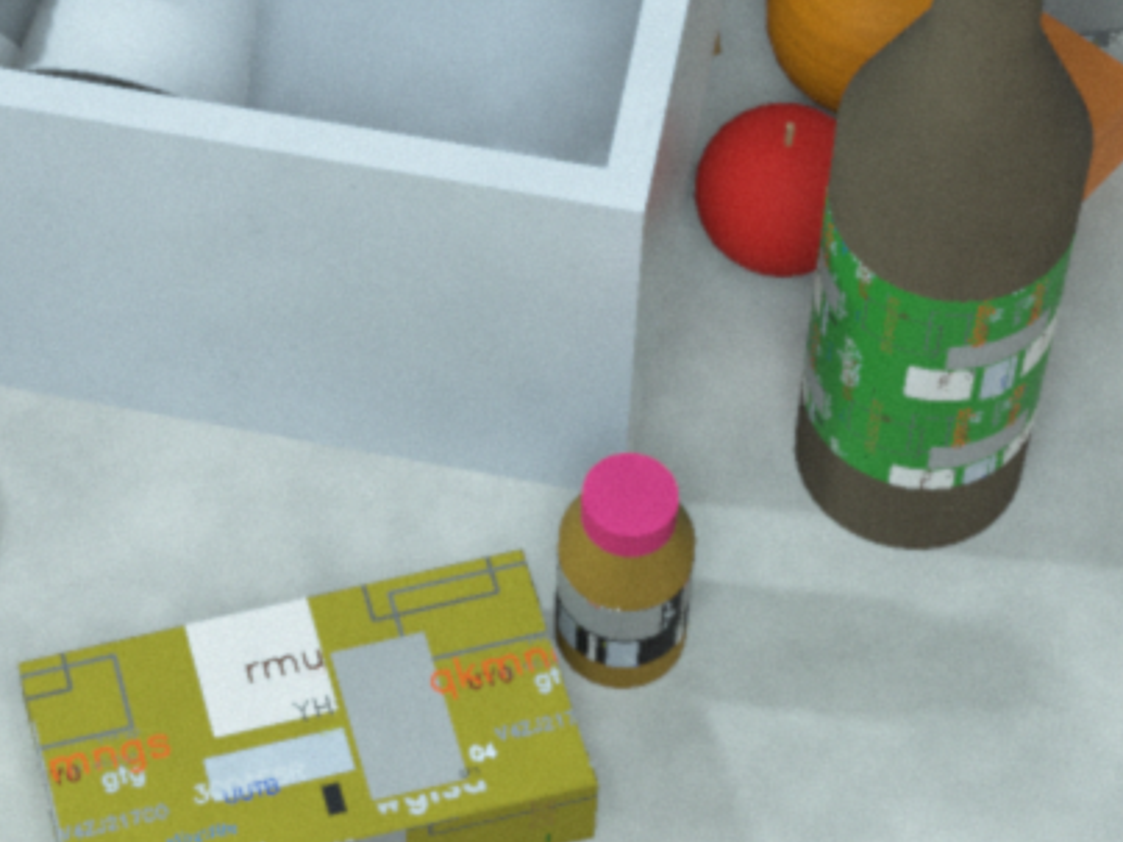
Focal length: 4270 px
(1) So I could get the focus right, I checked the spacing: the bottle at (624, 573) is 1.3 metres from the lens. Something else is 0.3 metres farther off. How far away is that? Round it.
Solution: 1.6 metres
